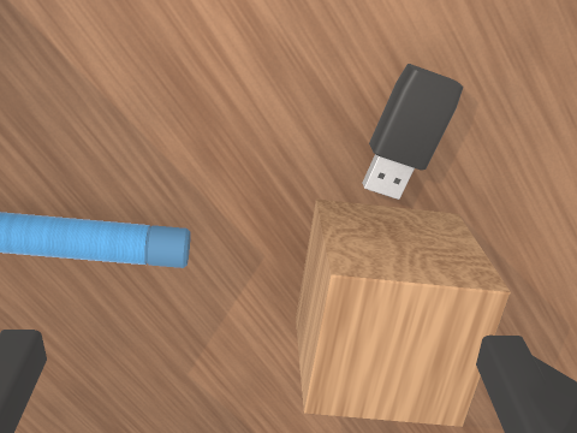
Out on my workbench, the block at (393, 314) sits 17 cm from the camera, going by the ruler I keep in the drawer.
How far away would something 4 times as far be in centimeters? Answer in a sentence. That would be 68 cm.
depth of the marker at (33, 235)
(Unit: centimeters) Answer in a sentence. The depth is 19.6 cm.
